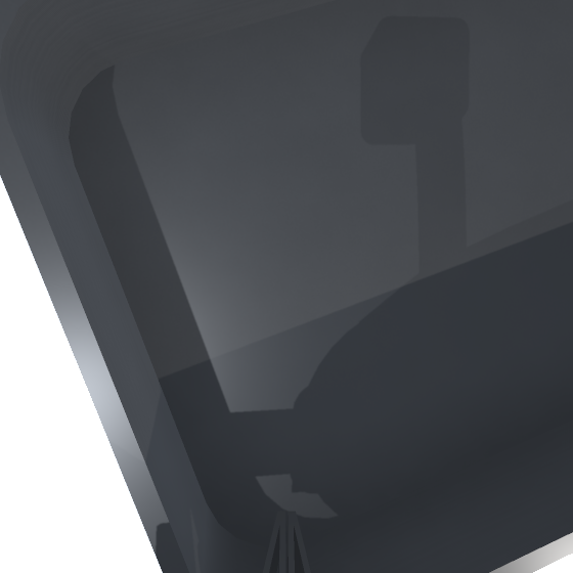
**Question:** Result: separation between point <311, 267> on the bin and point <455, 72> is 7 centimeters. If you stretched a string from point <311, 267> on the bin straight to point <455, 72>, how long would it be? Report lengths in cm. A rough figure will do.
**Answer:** It comes to 7 centimeters.

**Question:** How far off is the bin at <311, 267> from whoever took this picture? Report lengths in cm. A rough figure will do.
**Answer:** It's 12 centimeters away.

